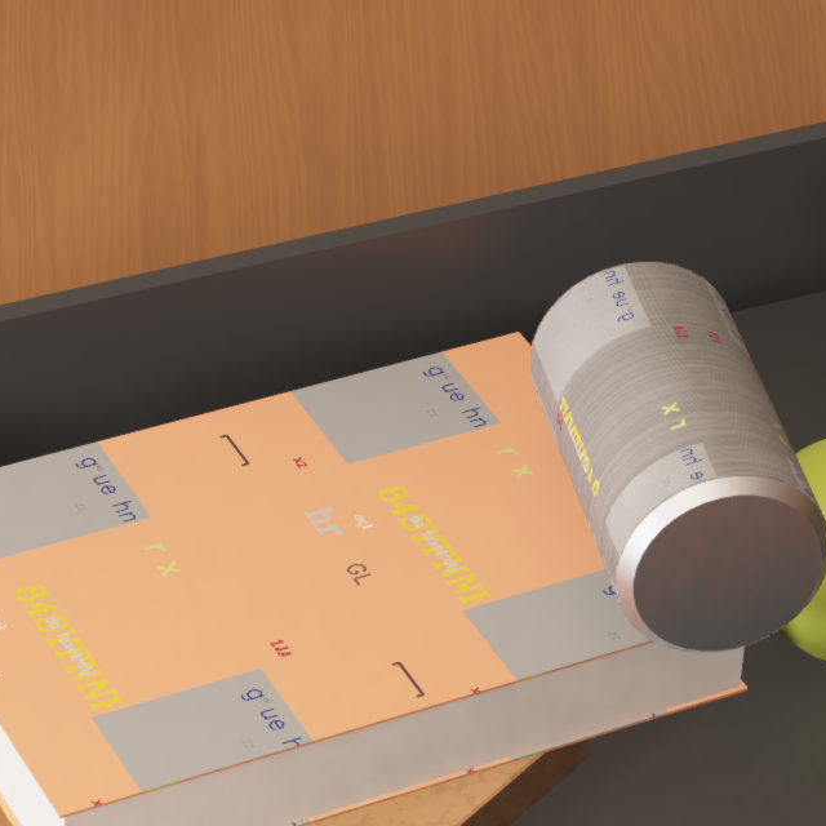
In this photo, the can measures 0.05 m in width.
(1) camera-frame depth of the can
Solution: 1.05 m
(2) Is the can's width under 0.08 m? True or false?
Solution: True
